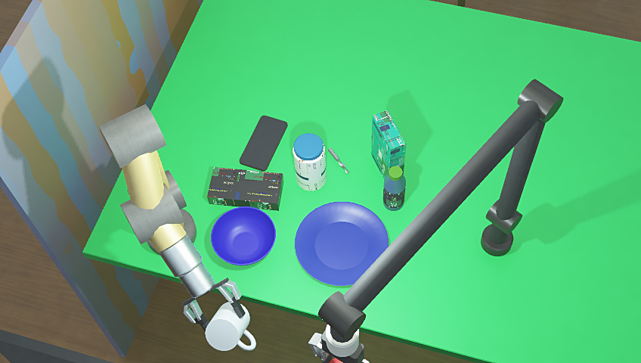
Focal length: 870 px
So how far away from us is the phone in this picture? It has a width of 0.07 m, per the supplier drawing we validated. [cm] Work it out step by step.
Physical size ≈ 7.0 cm (your figure)
Opposite edges: (251, 136), (276, 149)
Apparent size = √((276 - 251)² + (149 - 136)²) = 28 px
Depth = focal length · physical size / apparent size = 870 · 7.0 / 28 = 217.5 cm
